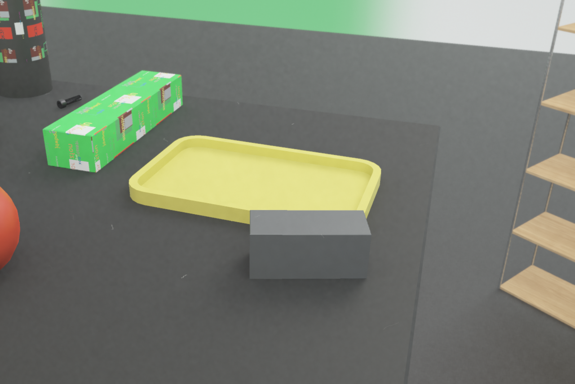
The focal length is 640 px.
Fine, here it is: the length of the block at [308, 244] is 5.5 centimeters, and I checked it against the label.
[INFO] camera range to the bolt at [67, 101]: 49.3 centimeters
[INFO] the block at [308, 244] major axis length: 5.5 centimeters
